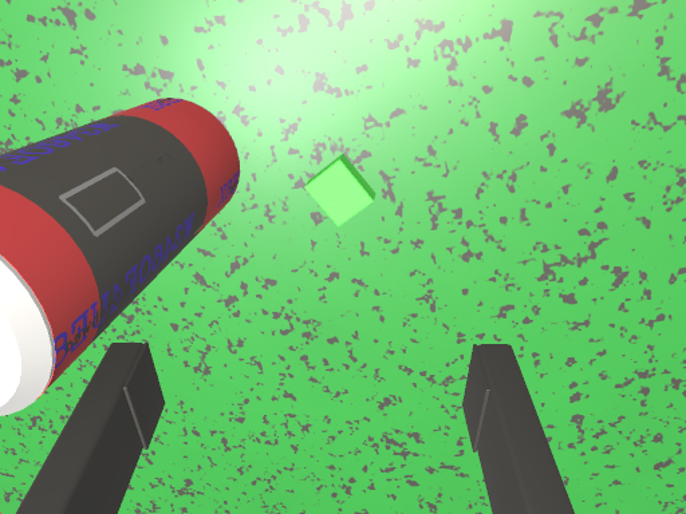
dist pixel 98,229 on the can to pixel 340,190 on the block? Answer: About 0.105 m
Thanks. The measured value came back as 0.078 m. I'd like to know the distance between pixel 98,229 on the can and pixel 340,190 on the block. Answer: 0.078 m
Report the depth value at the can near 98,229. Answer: About 0.093 m
